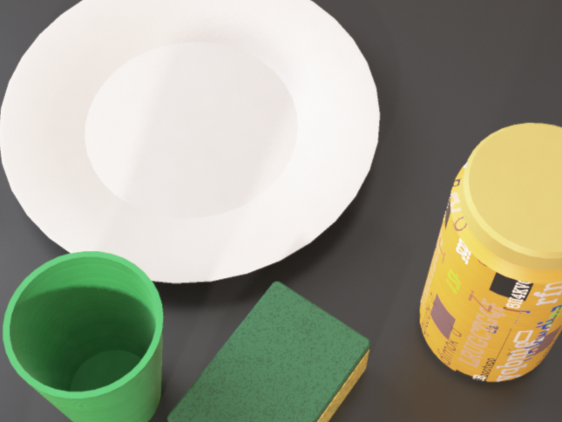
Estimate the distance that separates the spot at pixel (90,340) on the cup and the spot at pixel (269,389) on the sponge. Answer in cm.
10.3 cm.
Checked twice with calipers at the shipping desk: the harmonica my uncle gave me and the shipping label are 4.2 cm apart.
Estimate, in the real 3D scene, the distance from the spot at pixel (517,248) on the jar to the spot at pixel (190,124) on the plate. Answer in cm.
26.4 cm.
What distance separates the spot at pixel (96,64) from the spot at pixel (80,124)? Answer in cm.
4.5 cm.
